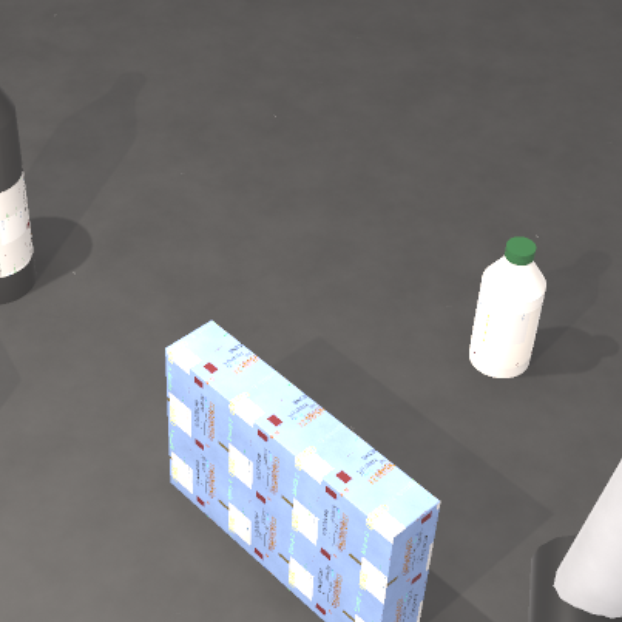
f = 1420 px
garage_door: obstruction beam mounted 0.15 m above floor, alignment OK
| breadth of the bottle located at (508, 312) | 0.06 m |
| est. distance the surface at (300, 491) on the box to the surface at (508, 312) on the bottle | 0.37 m |
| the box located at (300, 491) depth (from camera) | 1.23 m |
